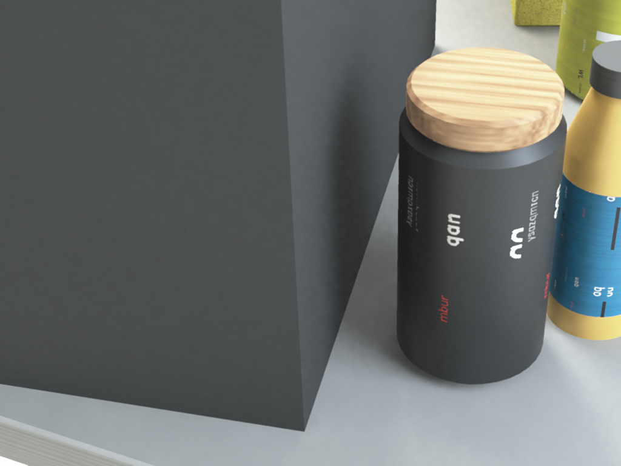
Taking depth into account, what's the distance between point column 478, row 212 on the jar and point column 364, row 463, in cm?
~12.4 centimetres.

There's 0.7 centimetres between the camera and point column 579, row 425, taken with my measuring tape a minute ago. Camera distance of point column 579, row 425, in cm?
It looks closer to 53.4 centimetres, so I'd double-check that 0.7 centimetres.

